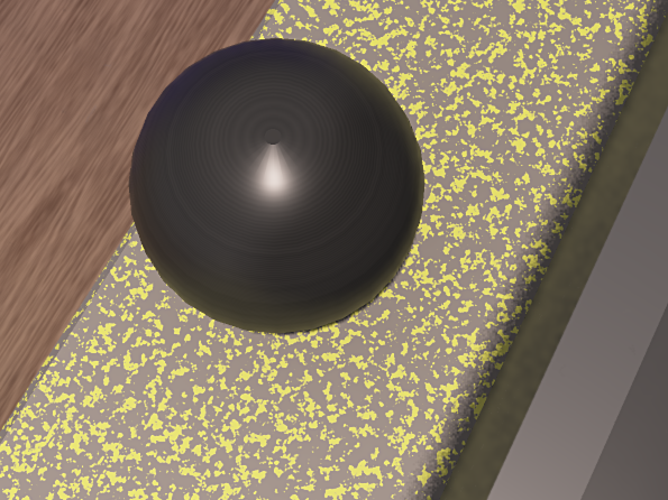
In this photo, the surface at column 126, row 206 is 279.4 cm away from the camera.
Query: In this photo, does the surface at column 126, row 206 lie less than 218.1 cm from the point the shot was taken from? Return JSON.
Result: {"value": false}
